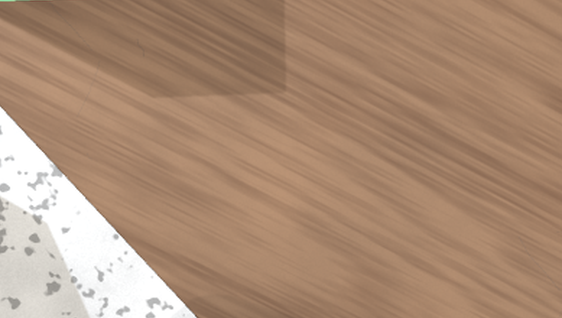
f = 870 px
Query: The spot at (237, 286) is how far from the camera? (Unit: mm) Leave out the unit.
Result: 366
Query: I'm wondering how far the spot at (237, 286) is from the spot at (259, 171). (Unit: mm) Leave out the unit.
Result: 50
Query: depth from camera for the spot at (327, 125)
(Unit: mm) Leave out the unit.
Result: 357
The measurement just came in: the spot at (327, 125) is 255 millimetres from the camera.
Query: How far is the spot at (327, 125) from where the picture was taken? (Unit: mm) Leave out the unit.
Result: 255
